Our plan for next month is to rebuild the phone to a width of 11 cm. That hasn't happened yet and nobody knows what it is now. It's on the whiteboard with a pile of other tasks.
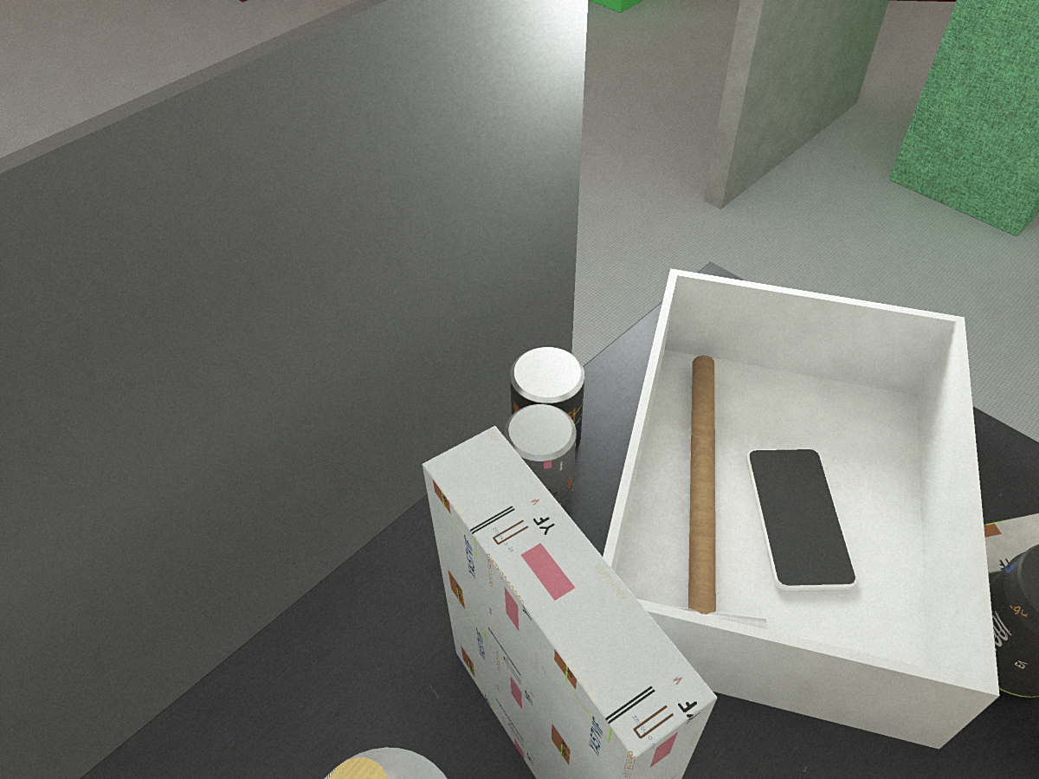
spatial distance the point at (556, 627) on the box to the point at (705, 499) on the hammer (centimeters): 40
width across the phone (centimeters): 8
